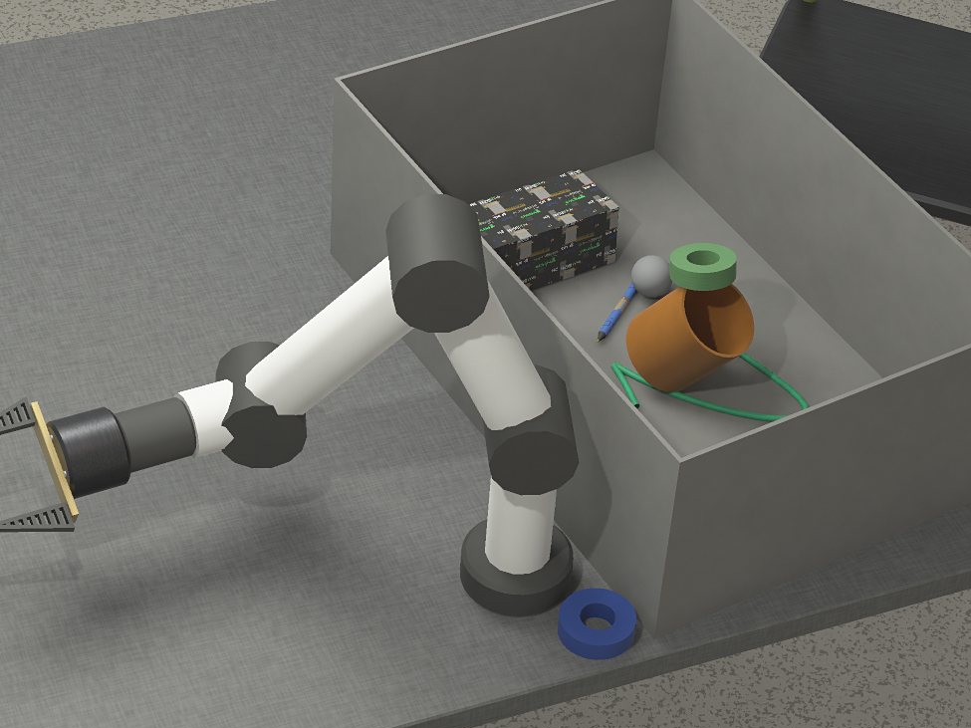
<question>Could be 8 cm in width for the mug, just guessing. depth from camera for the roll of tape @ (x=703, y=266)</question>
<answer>248 cm</answer>
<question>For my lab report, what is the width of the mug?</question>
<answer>9 cm</answer>
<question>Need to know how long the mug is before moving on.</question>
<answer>13 cm</answer>
